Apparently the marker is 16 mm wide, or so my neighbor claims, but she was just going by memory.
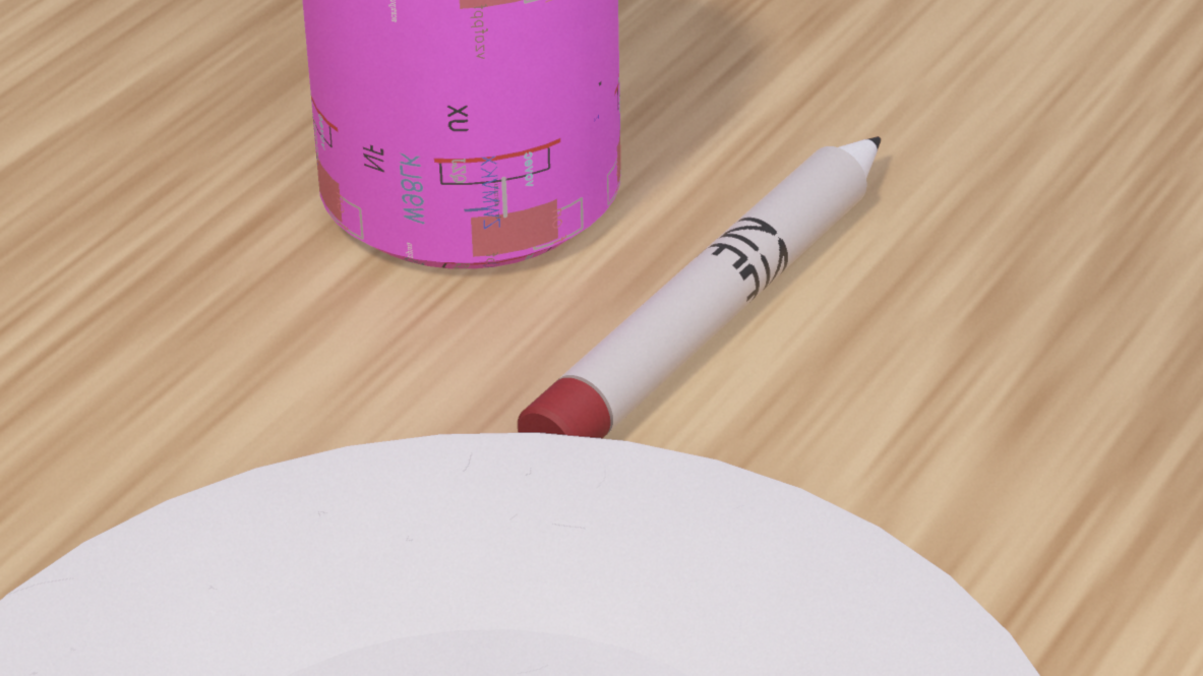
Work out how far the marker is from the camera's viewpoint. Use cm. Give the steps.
Actual span ≈ 1.5 cm
Endpoints: (684, 268), (729, 319)
Span in the image = sqrt((729 - 684)^2 + (319 - 268)^2) = 68 px
Focal length ≈ 2880 px
Depth = focal length * actual span / span in the image = 2880 * 1.5 / 68 = 63.5 cm
